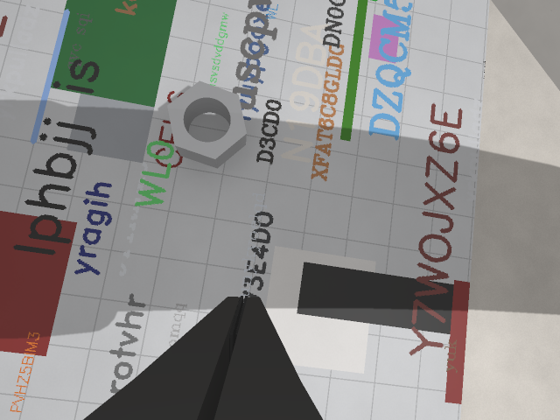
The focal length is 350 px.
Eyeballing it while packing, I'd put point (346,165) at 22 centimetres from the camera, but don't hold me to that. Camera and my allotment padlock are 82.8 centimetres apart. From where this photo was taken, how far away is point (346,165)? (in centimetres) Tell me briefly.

It's roughly 21.7 centimetres from the lens.

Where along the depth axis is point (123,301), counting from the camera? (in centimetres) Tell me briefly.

Roughly 19.1 centimetres from the viewpoint.

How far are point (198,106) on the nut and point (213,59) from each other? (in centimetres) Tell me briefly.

Looks like 3.8 centimetres.

